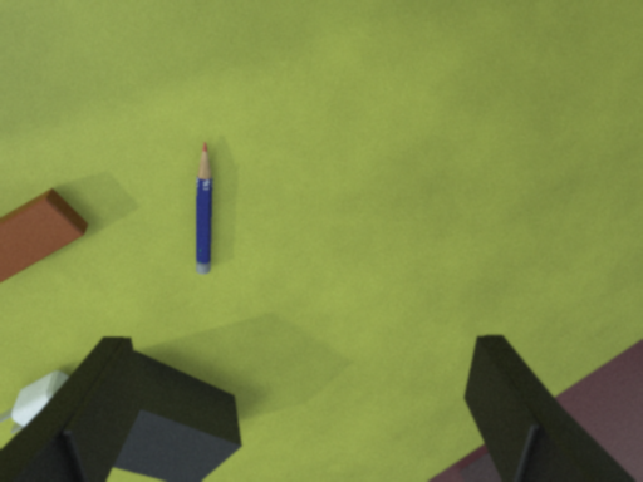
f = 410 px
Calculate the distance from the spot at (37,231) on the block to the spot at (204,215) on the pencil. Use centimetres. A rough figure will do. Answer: About 9cm, straight-line.
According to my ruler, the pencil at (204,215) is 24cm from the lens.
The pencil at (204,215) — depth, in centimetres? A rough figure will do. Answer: Based on your figure, 24cm.
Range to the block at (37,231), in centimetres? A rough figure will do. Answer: Depth: 21cm.
